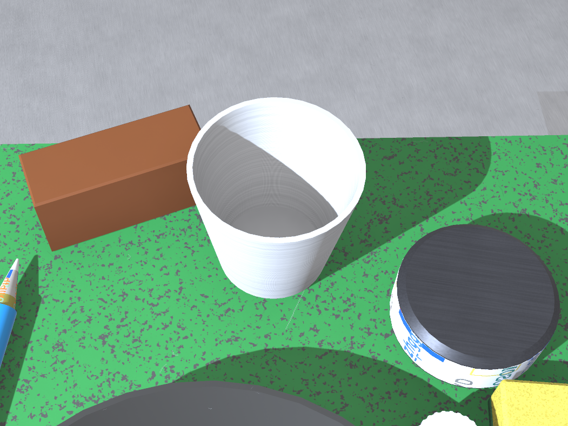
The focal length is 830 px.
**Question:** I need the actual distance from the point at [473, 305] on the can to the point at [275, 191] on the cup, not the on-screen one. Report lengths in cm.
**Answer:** About 13.2 centimetres

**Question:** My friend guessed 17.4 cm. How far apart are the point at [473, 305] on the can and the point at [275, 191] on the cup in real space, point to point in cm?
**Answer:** About 13.2 centimetres

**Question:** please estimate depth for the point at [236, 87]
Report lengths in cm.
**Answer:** About 162.2 centimetres

